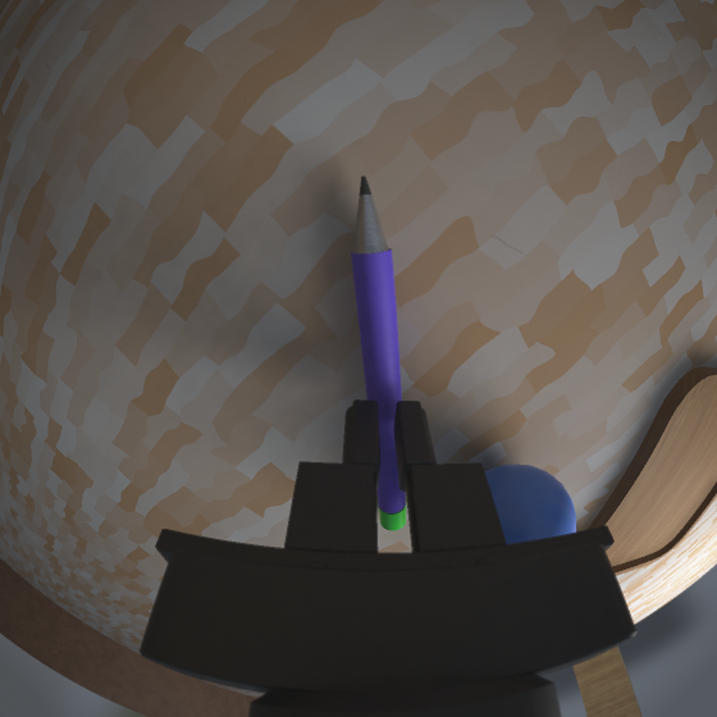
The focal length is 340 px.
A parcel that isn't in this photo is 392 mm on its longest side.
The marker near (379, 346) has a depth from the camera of 107 mm.
